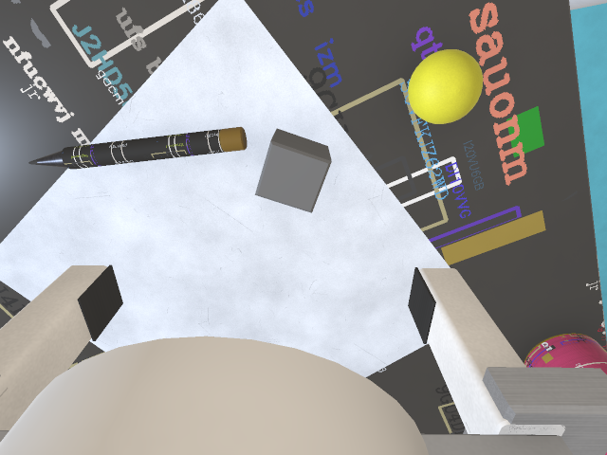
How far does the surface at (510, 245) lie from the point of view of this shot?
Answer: 0.261 m.
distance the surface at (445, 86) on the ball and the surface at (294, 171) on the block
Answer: 0.091 m.
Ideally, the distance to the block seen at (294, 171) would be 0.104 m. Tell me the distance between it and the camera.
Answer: 0.194 m.
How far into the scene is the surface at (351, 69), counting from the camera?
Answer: 0.209 m.
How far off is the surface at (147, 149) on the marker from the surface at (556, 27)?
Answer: 0.258 m.
